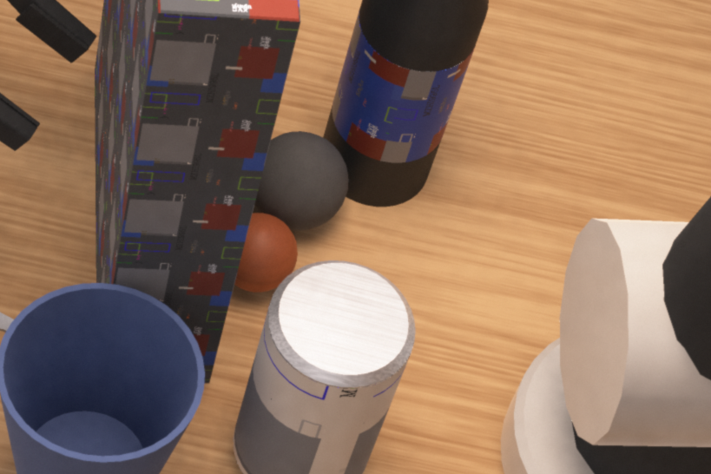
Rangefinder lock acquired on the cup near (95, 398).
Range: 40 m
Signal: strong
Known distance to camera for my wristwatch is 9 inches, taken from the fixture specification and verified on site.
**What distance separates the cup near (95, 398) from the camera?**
I think there's been a mix-up: it looks like 39.9 inches, not 40 m.

